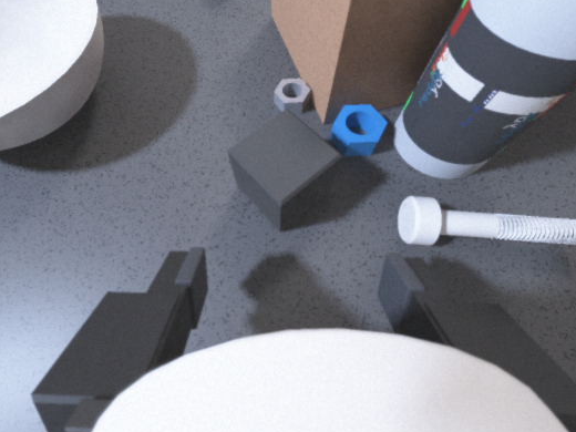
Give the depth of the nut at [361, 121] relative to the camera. 173 millimeters
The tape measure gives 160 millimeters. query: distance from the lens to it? 160 millimeters
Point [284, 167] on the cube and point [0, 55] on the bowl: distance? 208 millimeters
